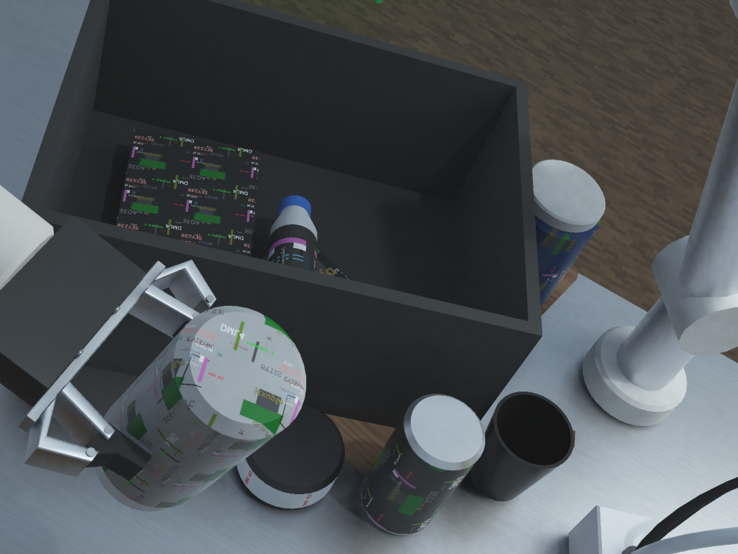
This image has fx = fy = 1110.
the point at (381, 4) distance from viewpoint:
269.5 centimetres.
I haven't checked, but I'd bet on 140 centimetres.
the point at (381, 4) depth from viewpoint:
269.5 centimetres.
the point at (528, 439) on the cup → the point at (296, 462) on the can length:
21.5 centimetres.
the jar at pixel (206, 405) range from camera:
53.4 centimetres.
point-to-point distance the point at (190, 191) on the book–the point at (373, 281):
19.3 centimetres.
